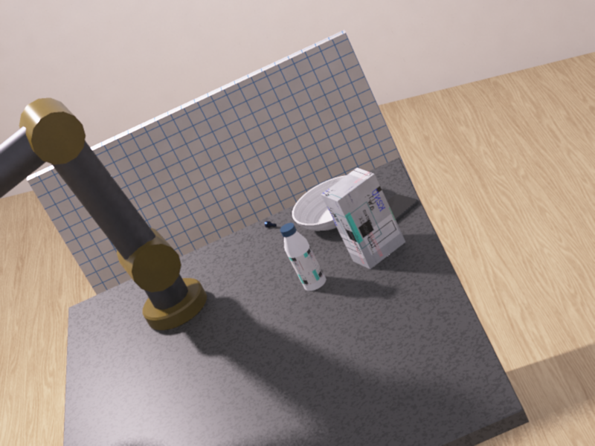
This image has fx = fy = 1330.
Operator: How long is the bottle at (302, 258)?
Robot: 15 cm.
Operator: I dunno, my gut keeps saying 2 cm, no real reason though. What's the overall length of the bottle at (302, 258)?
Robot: 15 cm.
